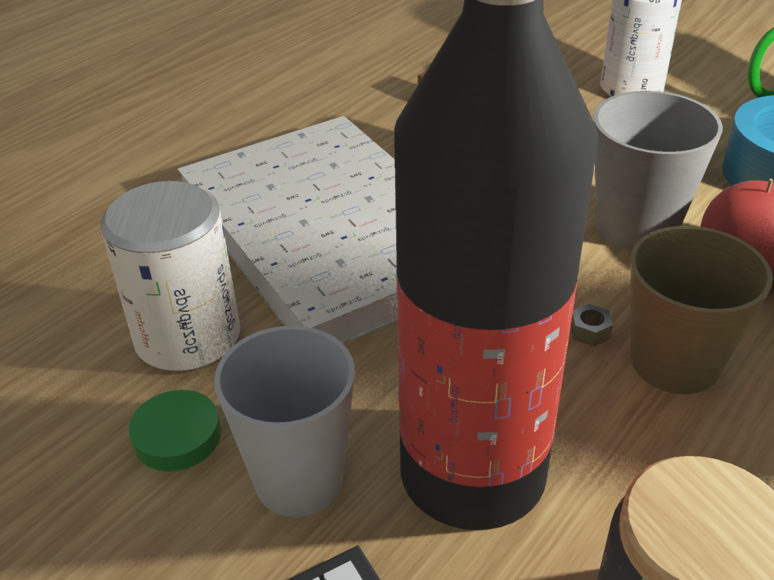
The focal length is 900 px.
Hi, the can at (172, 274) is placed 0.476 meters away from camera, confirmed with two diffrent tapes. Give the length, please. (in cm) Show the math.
Depth = 47.6 cm (as stated)
Edge pixels: (150, 183), (202, 367)
Span in pixels = sqrt((202 - 150)^2 + (367 - 183)^2) = 191 px
Actual span = depth * span in pixels / focal length = 47.6 * 191 / 900 = 10.1 cm
